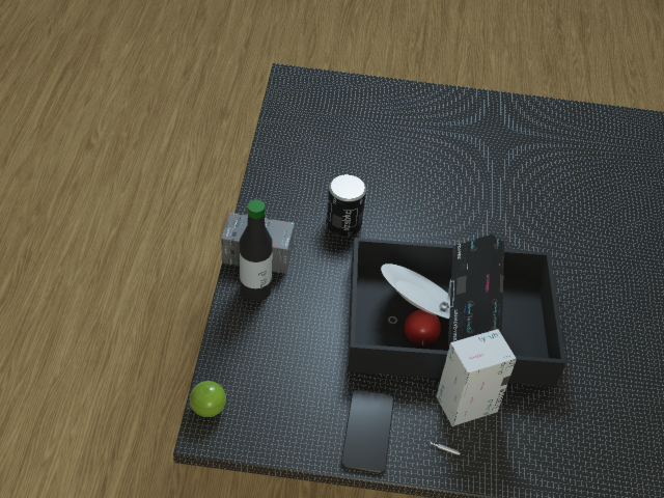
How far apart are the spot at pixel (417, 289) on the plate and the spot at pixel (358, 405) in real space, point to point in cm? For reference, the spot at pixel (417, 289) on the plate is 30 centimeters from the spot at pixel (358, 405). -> 30 centimeters
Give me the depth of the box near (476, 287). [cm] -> 191 centimeters
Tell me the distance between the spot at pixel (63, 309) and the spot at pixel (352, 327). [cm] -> 164 centimeters
